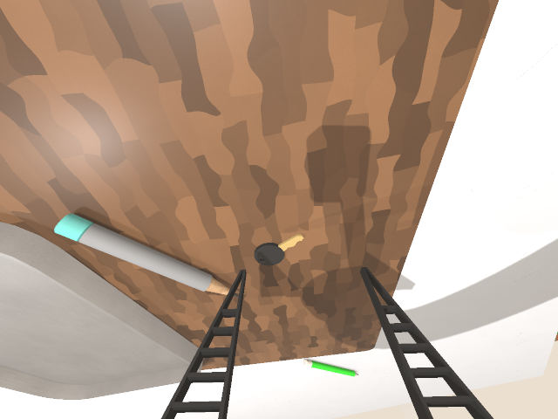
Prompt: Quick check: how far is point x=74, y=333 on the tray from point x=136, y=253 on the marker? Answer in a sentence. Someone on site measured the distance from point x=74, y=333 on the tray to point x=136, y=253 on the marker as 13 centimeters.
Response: From point x=74, y=333 on the tray to point x=136, y=253 on the marker it is 13 centimeters.

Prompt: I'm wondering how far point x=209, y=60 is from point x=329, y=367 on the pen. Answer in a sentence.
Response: The direct distance between point x=329, y=367 on the pen and point x=209, y=60 works out to 30.5 centimeters.

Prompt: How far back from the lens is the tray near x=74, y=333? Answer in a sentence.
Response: The distance between the lens and the tray near x=74, y=333 is 16.5 centimeters.

